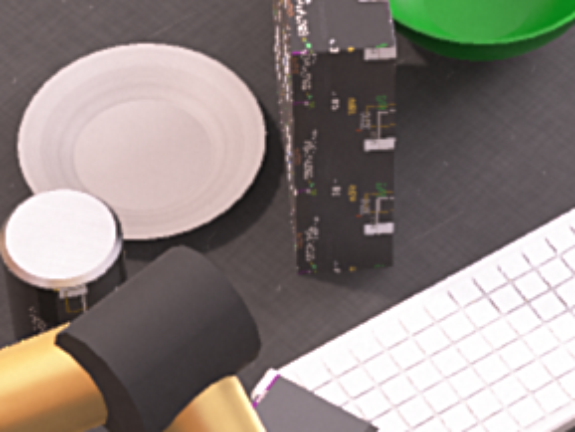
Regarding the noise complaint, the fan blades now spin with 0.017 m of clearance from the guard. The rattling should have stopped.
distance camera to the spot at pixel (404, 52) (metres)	2.03
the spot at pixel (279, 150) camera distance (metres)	1.99
